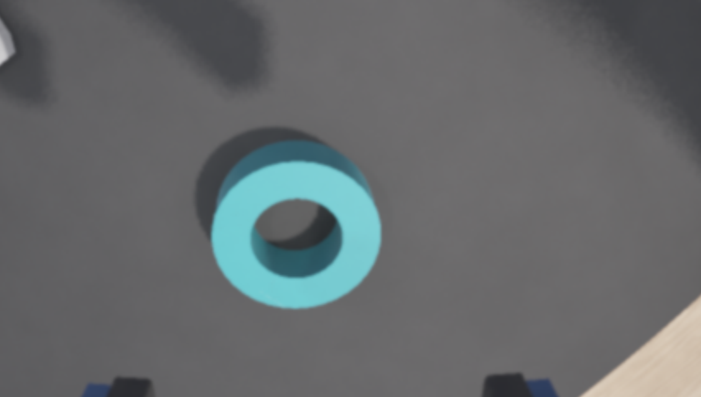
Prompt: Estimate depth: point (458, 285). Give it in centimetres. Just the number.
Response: 25.5

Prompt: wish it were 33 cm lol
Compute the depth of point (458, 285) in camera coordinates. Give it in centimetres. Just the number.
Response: 25.5

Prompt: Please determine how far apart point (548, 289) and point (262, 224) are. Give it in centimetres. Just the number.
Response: 12.5

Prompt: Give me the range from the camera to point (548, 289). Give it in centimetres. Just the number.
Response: 26.2

